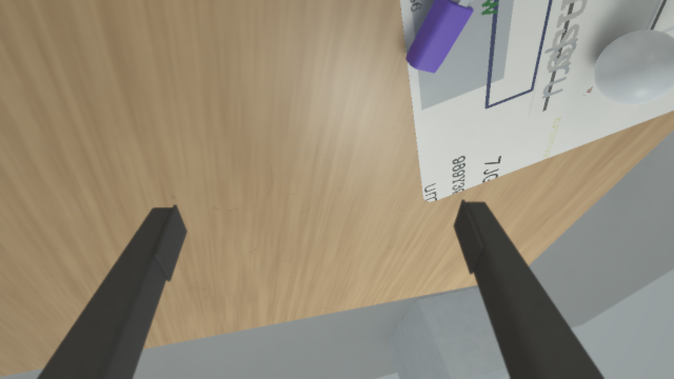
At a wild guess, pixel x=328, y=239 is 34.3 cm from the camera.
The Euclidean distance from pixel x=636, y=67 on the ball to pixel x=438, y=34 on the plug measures 12.2 cm.
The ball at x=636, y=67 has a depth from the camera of 21.1 cm.
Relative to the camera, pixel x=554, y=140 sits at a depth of 30.1 cm.
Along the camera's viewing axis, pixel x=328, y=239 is 32.3 cm out.
